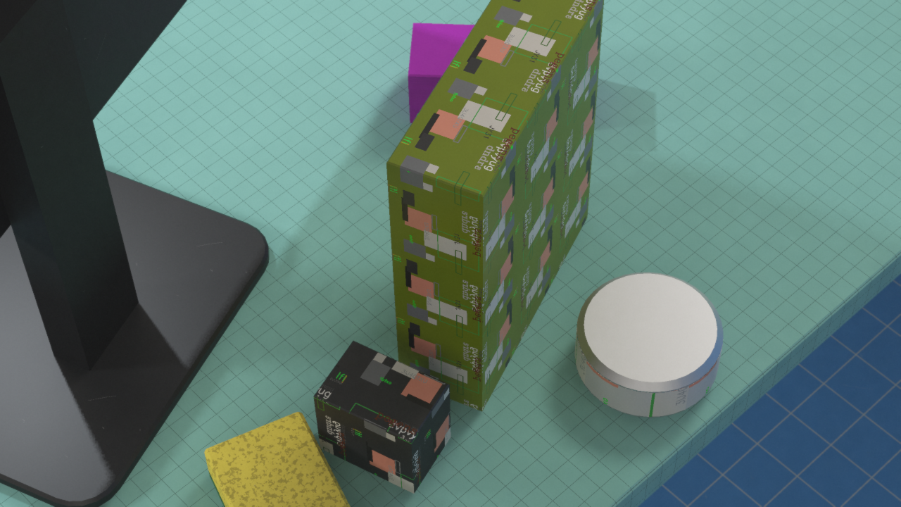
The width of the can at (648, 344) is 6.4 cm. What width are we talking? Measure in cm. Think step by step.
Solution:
Actual size ≈ 6.4 cm (given)
There's nothing to calculate: the width is 6.4 cm.
